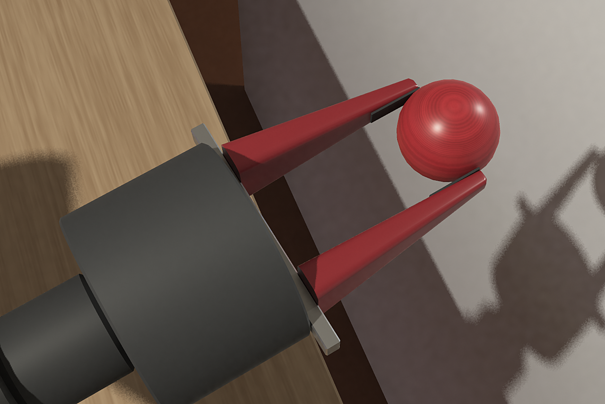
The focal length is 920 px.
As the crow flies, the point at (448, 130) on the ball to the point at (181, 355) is 5 inches.
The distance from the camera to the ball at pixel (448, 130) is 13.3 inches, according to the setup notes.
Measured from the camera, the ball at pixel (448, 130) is 13.3 inches away.
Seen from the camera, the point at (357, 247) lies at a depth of 12.9 inches.
